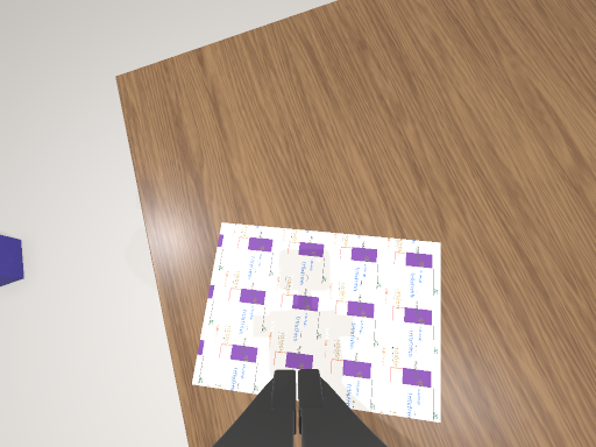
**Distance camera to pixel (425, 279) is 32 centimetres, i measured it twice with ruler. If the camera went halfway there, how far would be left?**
16 centimetres

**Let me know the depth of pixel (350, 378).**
30.2 centimetres

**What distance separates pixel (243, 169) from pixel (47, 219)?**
105.8 centimetres

